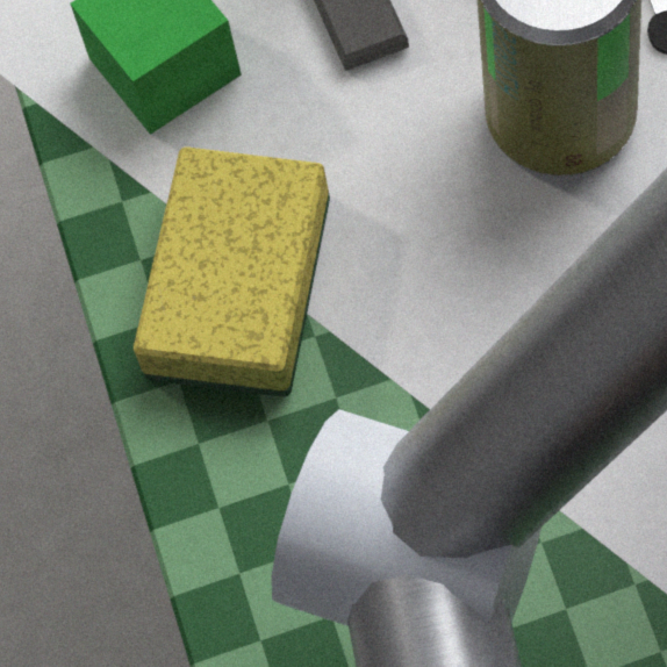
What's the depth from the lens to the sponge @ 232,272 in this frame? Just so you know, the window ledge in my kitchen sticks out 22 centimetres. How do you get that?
Actual size ≈ 9.9 cm
Edges: (208, 387), (255, 155)
Apparent size = √((255 − 208)² + (387 − 155)²) = 237 px
Focal length ≈ 2610 px
Distance = focal length × actual size / apparent size = 2610 × 9.9 / 237 = 109.0 cm
